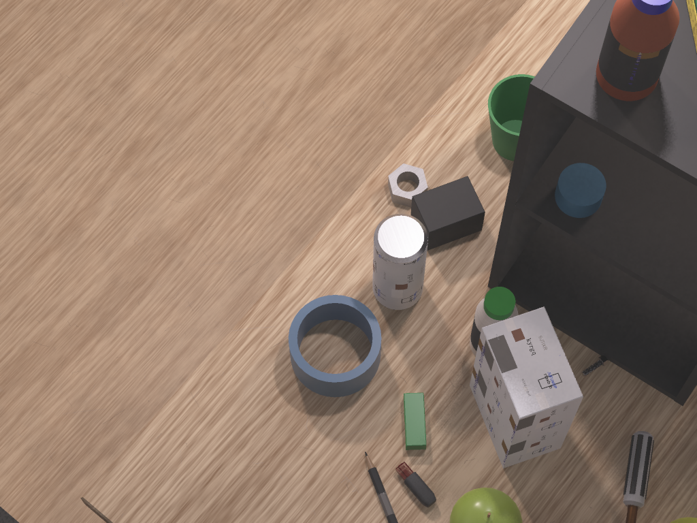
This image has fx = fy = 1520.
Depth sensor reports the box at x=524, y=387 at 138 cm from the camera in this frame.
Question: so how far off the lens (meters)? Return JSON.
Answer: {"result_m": 1.38}

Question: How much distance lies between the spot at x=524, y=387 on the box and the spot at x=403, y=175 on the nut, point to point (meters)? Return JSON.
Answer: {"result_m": 0.35}

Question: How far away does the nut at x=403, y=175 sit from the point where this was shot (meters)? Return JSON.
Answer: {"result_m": 1.64}

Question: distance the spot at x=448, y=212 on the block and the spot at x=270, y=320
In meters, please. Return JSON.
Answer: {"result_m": 0.22}

